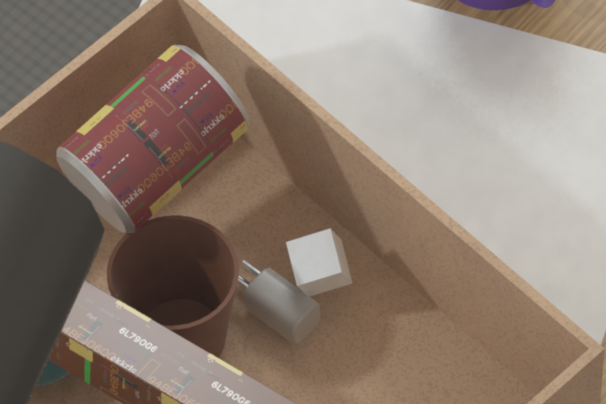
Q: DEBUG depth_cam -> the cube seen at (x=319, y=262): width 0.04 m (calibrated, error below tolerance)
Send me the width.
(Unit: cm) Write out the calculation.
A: Physical size ≈ 4.0 cm (given)
There's nothing to calculate: the width is 4.0 cm.
